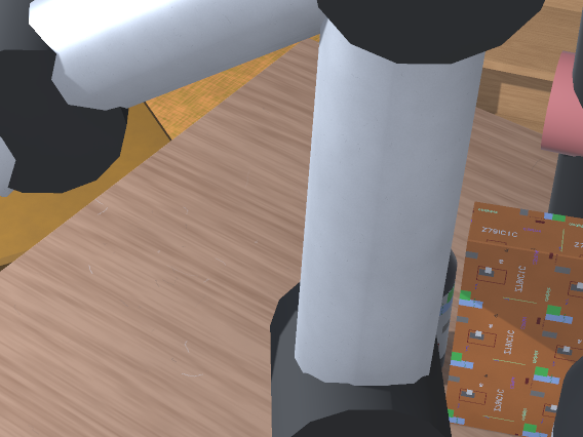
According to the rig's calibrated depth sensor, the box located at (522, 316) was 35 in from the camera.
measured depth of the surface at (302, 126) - 48.8 in.
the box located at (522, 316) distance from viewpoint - 35 in.
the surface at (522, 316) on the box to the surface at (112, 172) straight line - 37.6 in.
